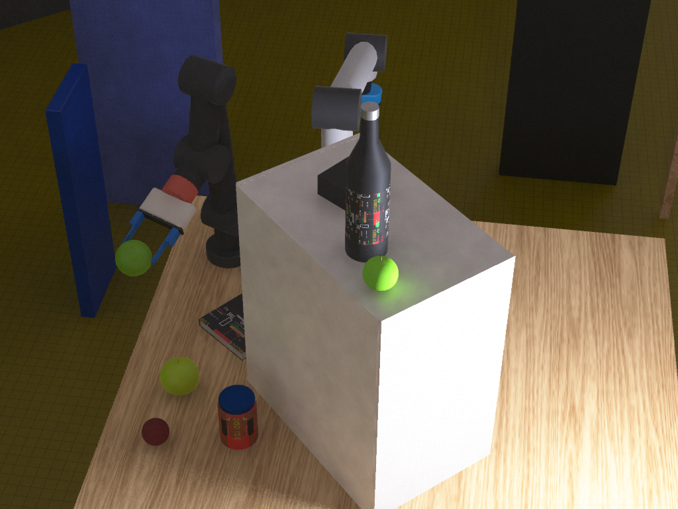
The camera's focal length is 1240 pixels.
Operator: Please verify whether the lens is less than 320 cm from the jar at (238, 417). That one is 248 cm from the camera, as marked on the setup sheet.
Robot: Yep.
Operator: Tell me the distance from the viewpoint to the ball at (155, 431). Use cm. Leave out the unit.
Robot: 252
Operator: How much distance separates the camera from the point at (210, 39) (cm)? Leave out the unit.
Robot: 413
